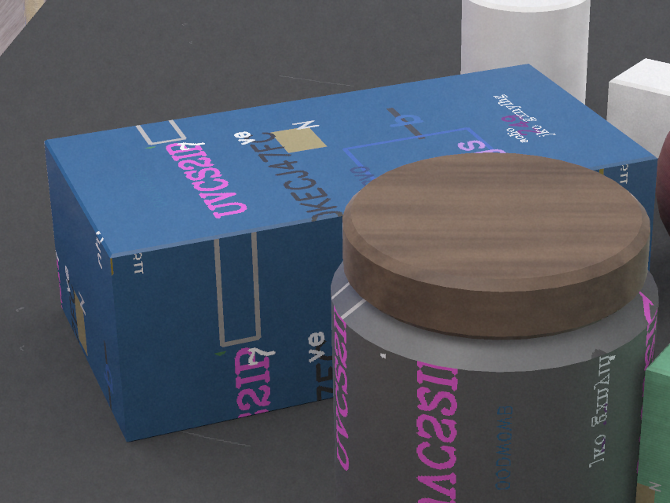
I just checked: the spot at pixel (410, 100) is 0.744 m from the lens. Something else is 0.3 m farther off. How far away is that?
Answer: 1.044 m
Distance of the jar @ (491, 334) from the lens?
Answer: 0.497 m
